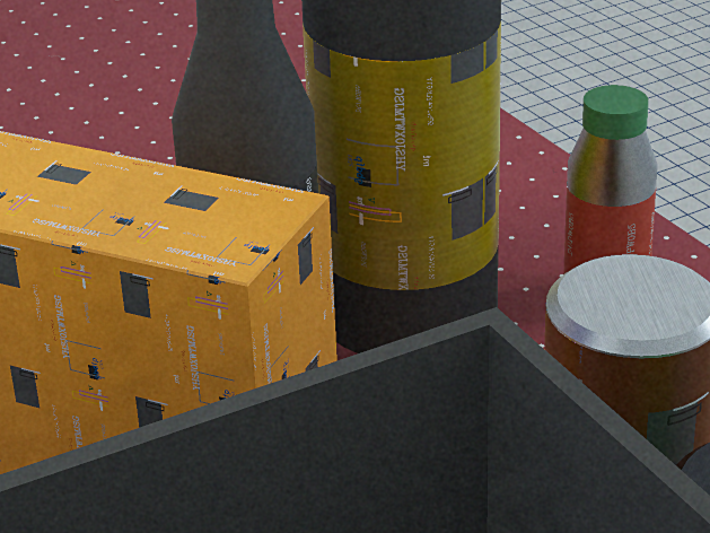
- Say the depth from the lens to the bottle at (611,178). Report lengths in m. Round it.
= 0.81
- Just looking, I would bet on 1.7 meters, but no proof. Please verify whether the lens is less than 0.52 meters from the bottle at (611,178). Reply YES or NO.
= NO
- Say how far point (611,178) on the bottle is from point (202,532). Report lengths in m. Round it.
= 0.34
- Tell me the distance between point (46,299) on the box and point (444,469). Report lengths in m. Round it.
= 0.16
